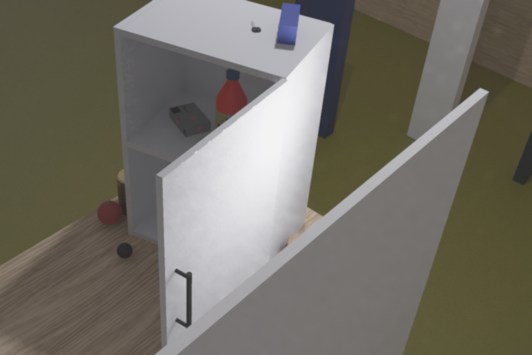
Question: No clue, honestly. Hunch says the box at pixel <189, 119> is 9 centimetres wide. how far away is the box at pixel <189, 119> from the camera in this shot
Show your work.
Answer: Actual span ≈ 7.8 cm
Edge pixels: (174, 123), (205, 115)
Span in pixels = sqrt((205 - 174)^2 + (123 - 115)^2) = 32 px
Focal length ≈ 670 px
Distance from the camera = focal length * actual span / span in pixels = 670 * 7.8 / 32 = 163.3 cm
